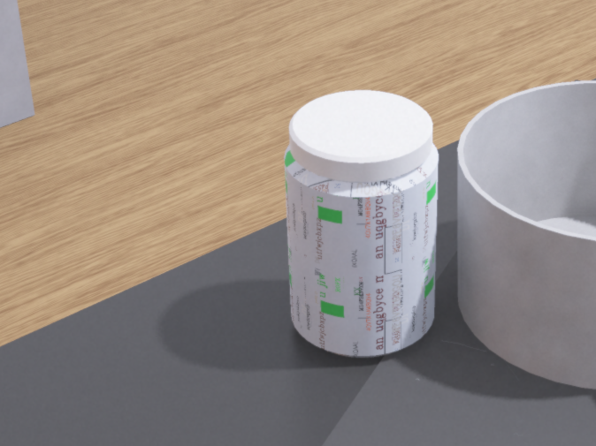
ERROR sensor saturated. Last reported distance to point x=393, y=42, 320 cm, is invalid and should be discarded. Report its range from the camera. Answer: Around 285.9 cm
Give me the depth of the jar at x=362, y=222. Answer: Around 71.4 cm
